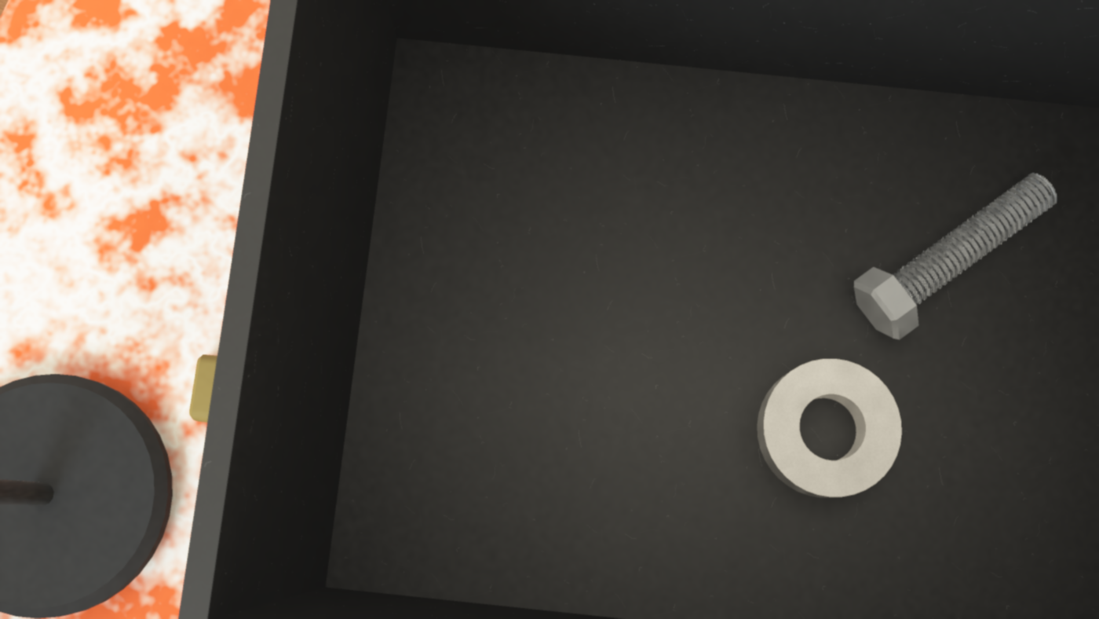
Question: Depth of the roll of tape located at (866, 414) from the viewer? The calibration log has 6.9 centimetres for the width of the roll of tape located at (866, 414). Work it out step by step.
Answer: Physical size = 6.9 cm (given)
Edges: (768, 466), (890, 393)
Apparent size = √((890 - 768)² + (466 - 393)²) = 142 px
Focal length ≈ 1260 px
Distance from the camera = focal length · physical size / apparent size = 1260 · 6.9 / 142 = 61.2 cm
